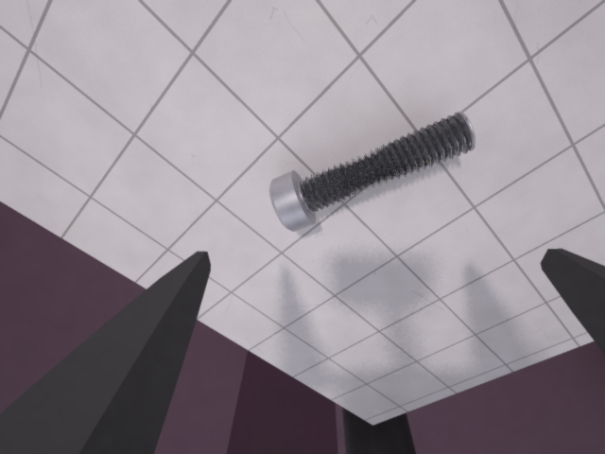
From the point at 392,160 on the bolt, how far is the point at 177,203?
12.8 cm
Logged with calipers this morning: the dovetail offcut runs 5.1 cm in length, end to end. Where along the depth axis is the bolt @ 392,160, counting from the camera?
14.3 cm
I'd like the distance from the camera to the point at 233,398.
202.7 cm
